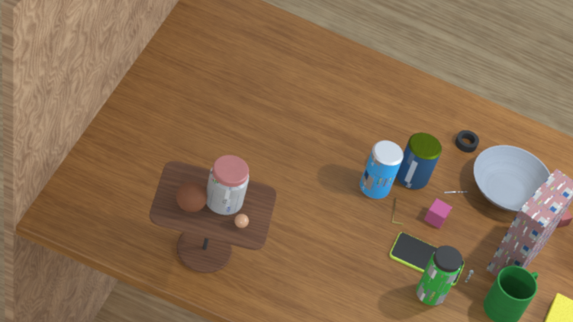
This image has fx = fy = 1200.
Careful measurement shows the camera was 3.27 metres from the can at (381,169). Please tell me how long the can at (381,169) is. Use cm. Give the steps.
Depth ≈ 327.0 cm, as given
Edge pixels: (370, 197), (392, 142)
Size in the image = √((392 - 370)² + (197 - 142)²) = 59 px
Actual size = depth × size in the image / focal length = 327.0 × 59 / 1200 = 16.1 cm
